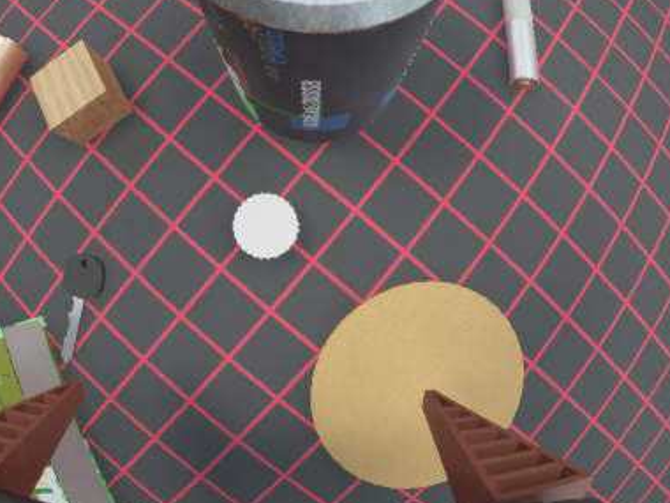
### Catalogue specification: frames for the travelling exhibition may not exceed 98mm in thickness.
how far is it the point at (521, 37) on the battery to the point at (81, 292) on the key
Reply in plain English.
Approximately 237mm.

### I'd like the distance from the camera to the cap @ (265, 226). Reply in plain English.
Looks like 172mm.

